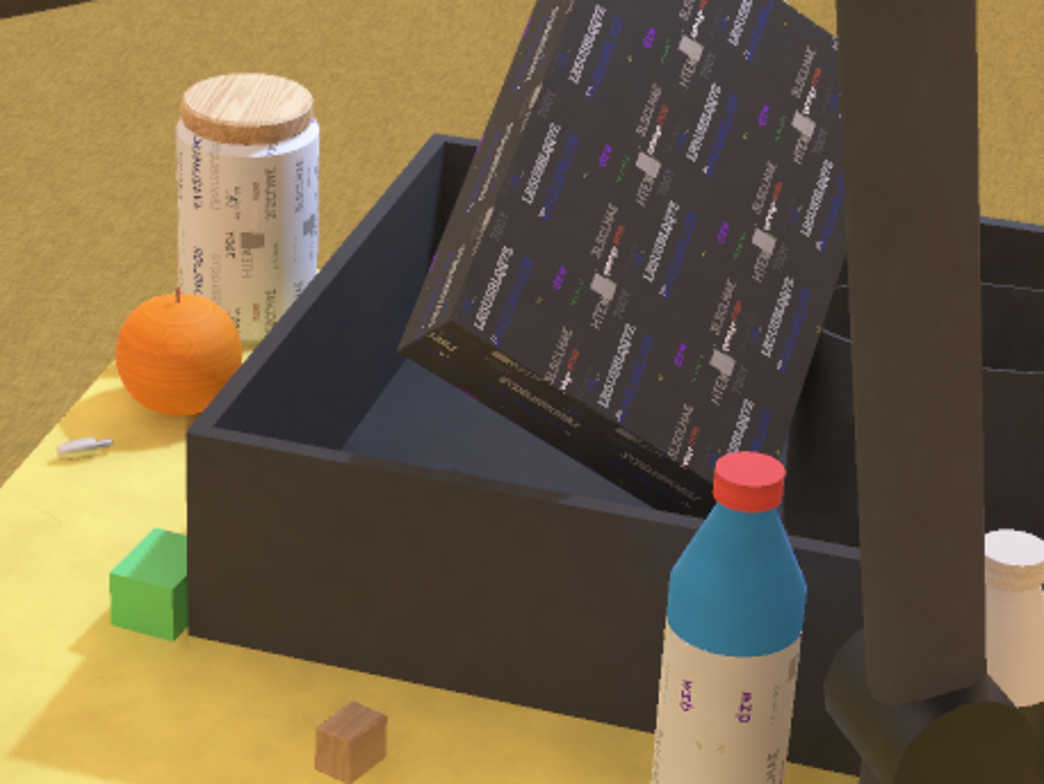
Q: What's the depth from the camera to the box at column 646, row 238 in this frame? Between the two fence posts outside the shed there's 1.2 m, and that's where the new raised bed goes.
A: 1.38 m
